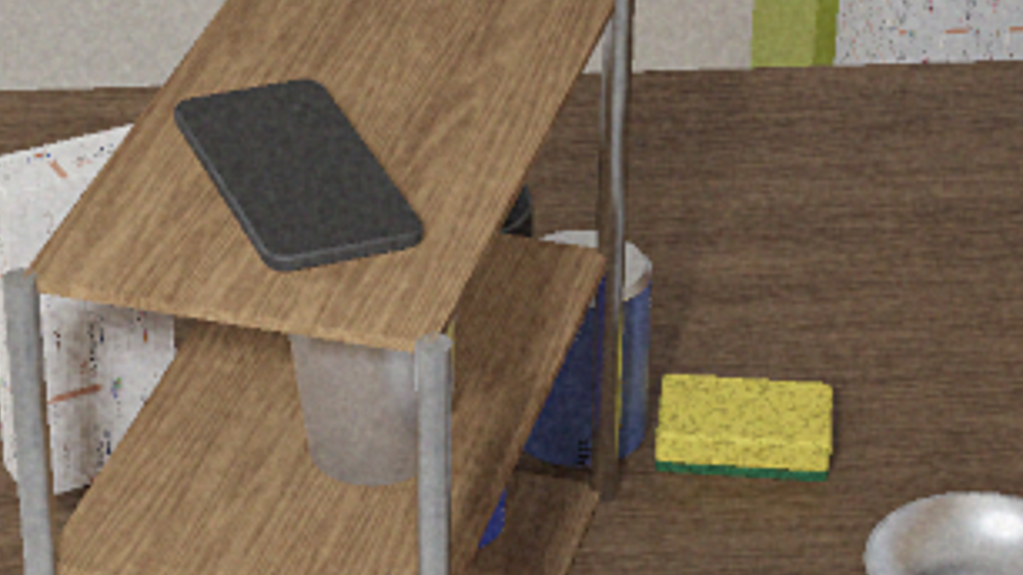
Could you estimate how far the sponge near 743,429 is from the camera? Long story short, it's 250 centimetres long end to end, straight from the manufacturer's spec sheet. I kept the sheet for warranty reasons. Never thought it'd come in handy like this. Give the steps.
250 centimetres can't be right, so I'll go by the picture.
True size ≈ 9.1 cm
Edges: (661, 422), (831, 433)
Apparent size = sqrt((831 - 661)^2 + (433 - 422)^2) = 170 px
Focal length ≈ 3370 px
Depth = focal length * true size / apparent size = 3370 * 9.1 / 170 = 180.4 cm
